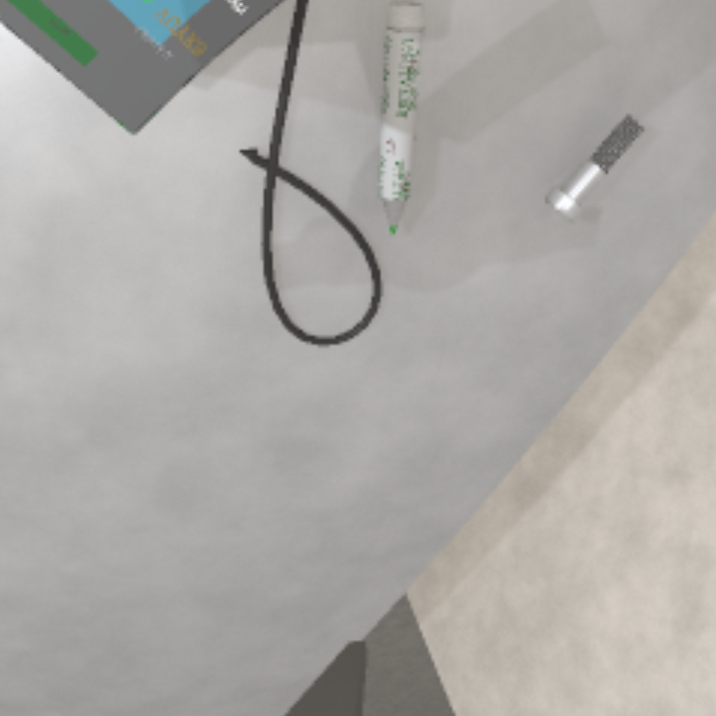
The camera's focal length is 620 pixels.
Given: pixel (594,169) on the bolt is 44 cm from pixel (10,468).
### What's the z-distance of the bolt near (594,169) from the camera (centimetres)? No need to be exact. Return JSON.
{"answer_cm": 36}

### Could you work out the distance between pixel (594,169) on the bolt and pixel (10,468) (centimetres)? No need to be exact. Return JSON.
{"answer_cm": 44}

